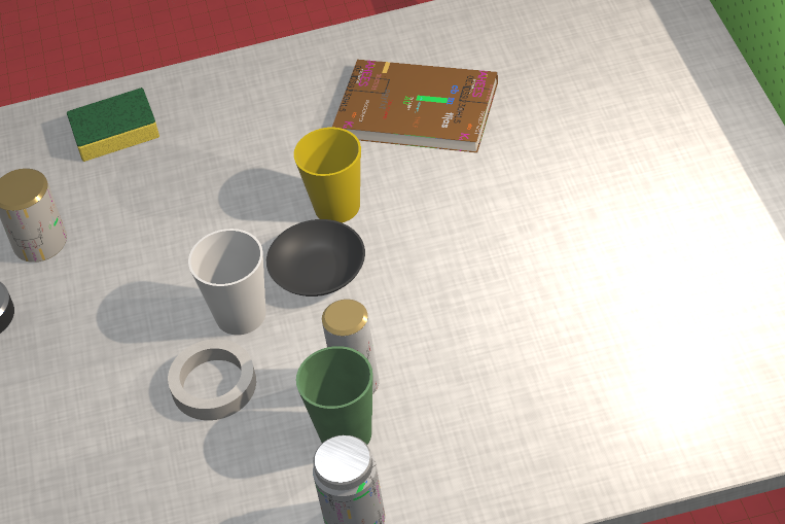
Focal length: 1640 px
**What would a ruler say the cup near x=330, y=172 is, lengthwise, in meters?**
0.12 m

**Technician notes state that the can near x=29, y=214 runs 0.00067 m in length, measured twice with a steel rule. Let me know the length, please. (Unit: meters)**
That 0.00067 m doesn't fit this picture. I'd estimate 0.12 m.

